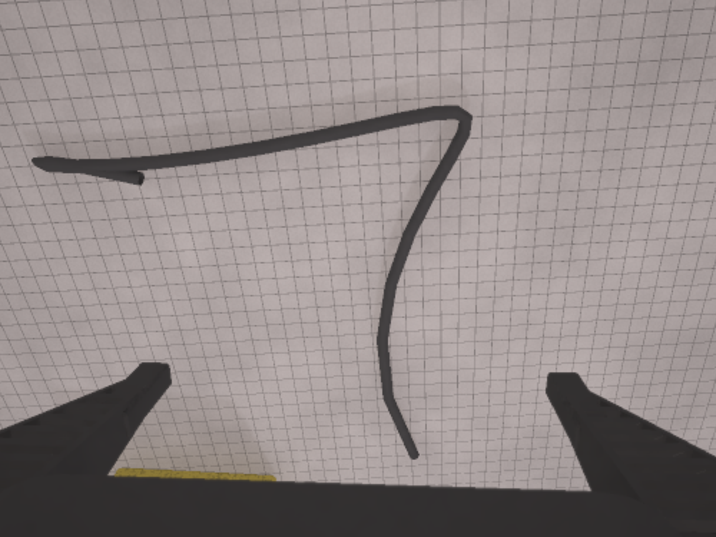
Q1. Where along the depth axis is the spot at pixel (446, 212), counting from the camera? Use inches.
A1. 7.8 in

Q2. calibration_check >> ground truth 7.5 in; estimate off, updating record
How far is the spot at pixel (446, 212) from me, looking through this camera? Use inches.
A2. 7.5 in

